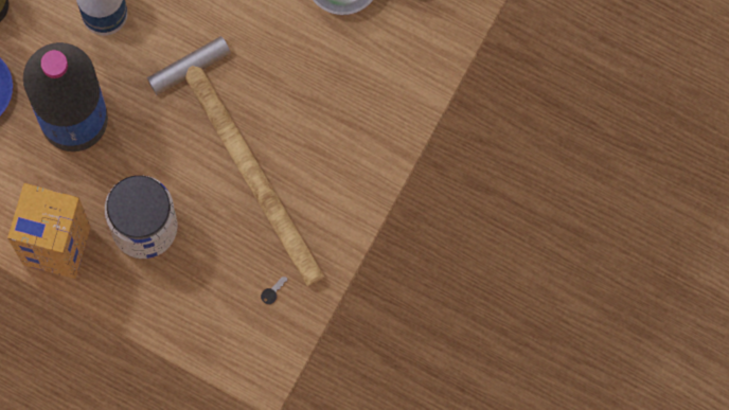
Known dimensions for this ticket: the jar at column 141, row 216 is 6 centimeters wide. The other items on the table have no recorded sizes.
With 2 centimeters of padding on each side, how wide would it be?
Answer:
That would be 10 centimeters.
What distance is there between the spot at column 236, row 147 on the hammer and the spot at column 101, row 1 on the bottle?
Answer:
19 centimeters
